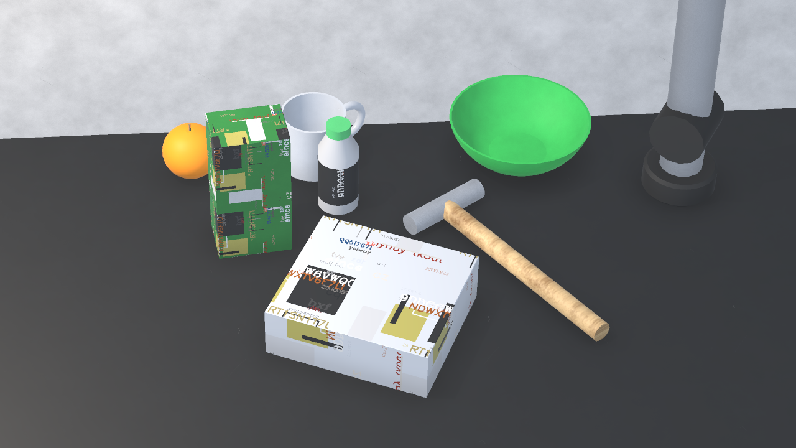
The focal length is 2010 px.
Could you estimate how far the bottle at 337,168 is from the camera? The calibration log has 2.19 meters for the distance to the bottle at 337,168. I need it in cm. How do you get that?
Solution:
Depth ≈ 219.0 cm (given)
No estimate is needed, so the answer is 219.0 cm.
